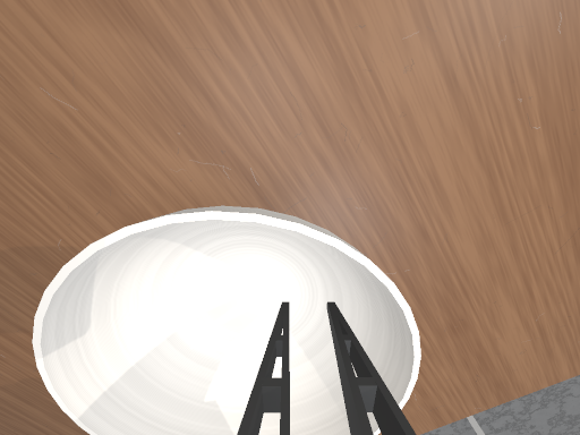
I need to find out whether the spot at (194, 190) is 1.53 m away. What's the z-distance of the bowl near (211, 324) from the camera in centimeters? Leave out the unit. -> 16.9
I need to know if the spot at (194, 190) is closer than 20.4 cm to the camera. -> Yep.
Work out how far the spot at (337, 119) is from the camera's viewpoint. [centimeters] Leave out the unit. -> 12.5
